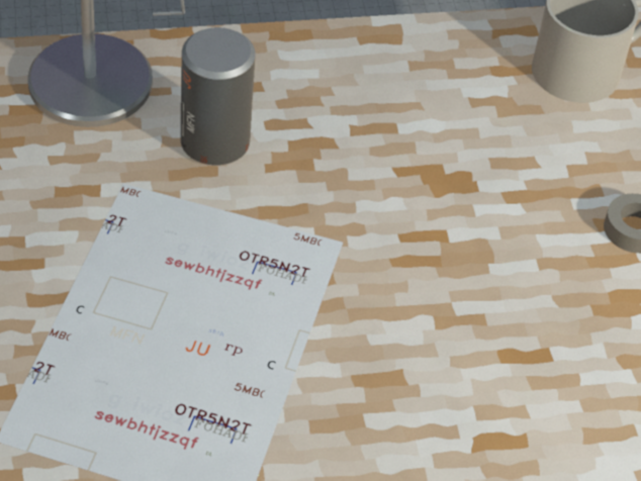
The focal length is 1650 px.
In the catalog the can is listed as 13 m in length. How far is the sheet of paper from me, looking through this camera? 140 centimetres
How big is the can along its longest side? About 13 centimetres, going by the photo. Is 13 m a typo?
